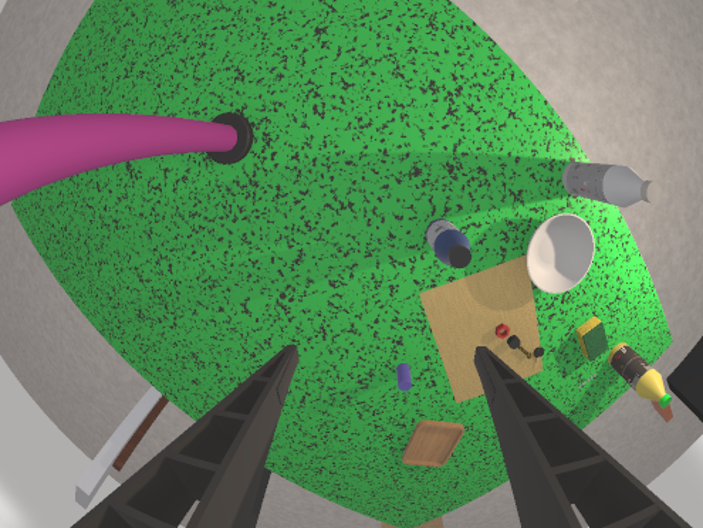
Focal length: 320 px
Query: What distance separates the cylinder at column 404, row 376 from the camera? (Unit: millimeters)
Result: 565
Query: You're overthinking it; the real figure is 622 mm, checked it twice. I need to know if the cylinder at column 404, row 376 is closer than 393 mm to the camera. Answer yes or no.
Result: no
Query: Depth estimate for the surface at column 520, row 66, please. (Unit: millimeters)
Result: 1129
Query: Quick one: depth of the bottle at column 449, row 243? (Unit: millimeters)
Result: 446
